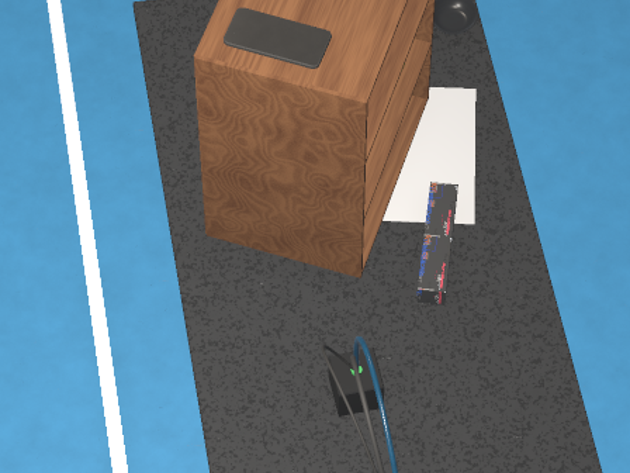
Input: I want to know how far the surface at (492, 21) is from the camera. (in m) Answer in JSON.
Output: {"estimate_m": 5.26}
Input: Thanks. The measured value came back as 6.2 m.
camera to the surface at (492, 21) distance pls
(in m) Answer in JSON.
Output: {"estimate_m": 6.2}
